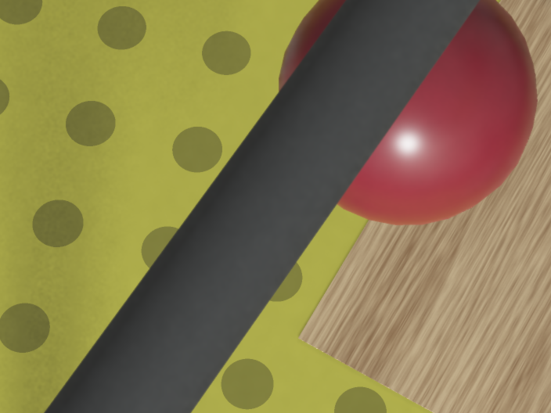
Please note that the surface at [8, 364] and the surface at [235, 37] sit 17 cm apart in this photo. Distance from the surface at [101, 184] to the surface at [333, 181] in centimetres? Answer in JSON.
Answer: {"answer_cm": 45}
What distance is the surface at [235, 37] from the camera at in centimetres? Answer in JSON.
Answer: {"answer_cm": 73}
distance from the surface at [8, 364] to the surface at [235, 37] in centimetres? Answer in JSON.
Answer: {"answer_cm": 17}
